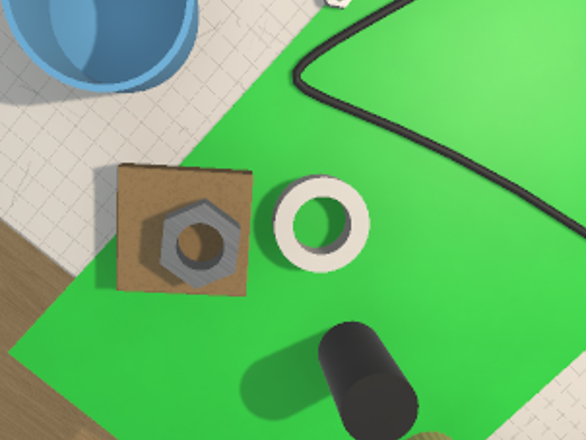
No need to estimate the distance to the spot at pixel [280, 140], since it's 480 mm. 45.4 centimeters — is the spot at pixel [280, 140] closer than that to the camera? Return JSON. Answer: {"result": false}
